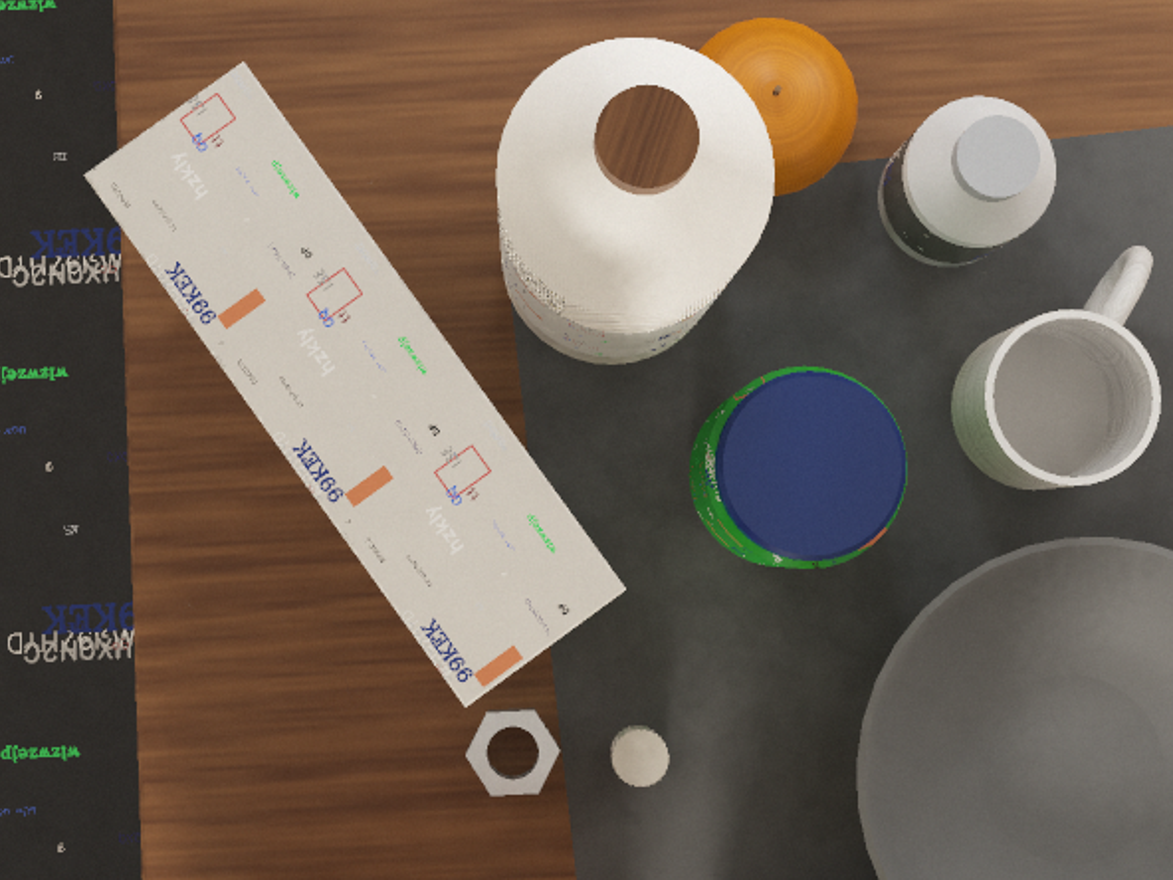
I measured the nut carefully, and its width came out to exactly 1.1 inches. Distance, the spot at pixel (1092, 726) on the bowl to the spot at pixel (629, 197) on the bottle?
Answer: 13.8 inches
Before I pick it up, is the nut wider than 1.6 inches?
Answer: no
